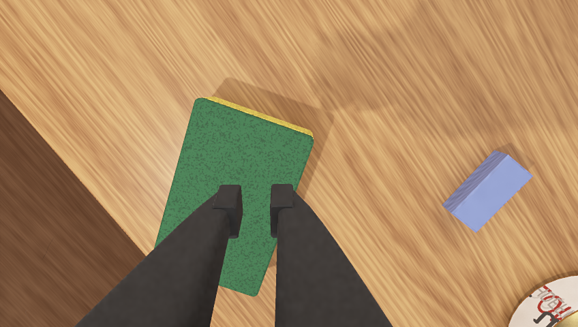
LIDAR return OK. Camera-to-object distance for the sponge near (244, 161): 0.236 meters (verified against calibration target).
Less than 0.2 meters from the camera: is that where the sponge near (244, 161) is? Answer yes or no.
No.
